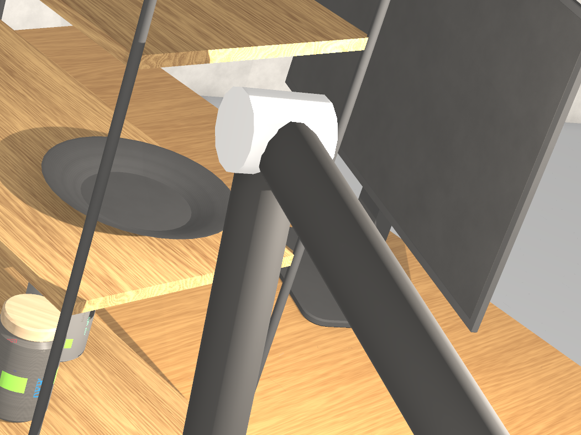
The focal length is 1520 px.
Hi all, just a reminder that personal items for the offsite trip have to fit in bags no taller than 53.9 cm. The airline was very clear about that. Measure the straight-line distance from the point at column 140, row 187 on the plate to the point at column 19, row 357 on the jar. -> Around 19.7 cm
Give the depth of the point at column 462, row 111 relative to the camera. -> Around 169 cm
